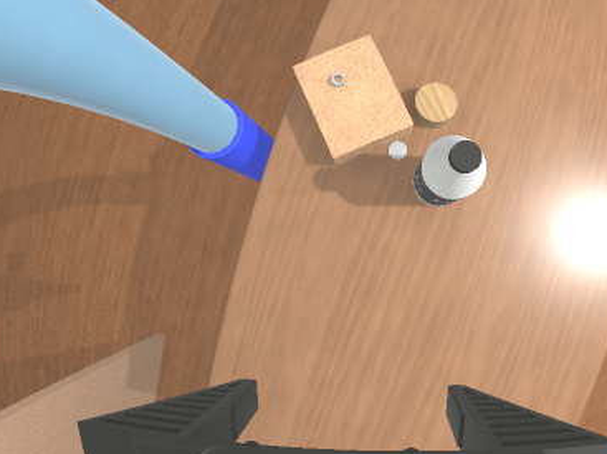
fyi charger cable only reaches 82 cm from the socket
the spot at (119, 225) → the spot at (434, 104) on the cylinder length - 147 cm.
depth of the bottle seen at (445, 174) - 40 cm.
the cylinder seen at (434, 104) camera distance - 53 cm.
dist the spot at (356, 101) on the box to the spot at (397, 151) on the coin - 9 cm.
